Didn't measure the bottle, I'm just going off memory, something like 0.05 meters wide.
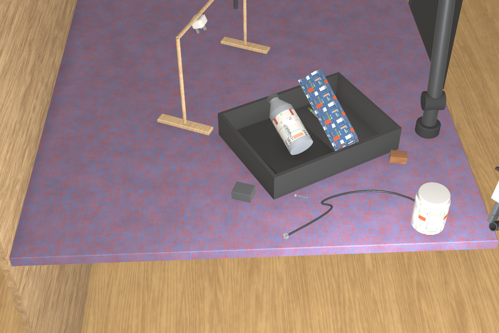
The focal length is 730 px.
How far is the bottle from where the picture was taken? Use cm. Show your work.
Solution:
Actual size ≈ 6.6 cm
Edge pixels: (276, 129), (298, 116)
Size in pixels = √((298 − 276)² + (129 − 116)²) = 26 px
Distance = focal length × actual size ÷ size in pixels = 730 × 6.6 ÷ 26 = 185.3 cm
